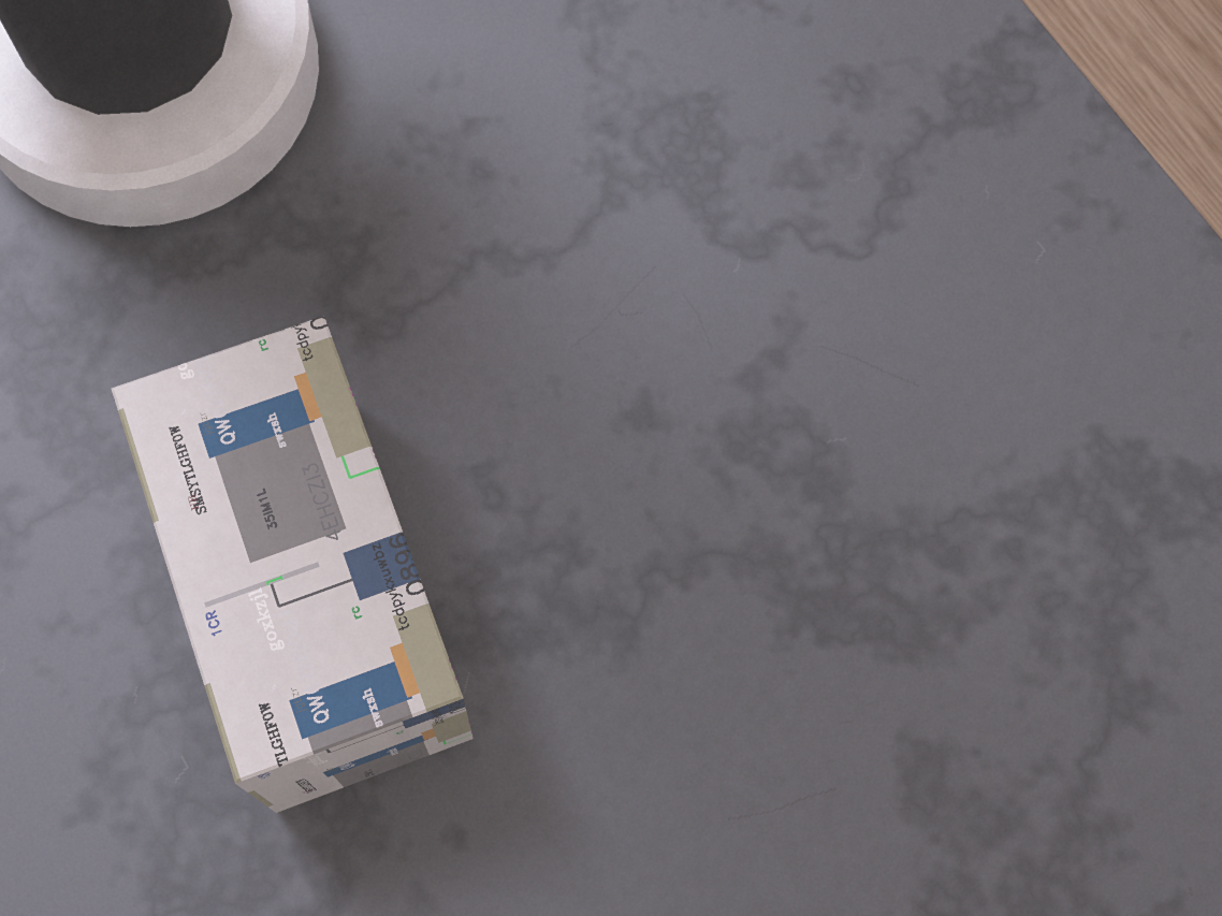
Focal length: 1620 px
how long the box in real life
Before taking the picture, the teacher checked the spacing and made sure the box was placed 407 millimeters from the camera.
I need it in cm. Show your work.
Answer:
Distance = 40.7 cm (your figure)
Opposite edges: (216, 352), (362, 780)
Size in pixels = sqrt((362 - 216)^2 + (780 - 352)^2) = 452 px
Real size = distance * size in pixels / focal length = 40.7 * 452 / 1620 = 11.4 cm
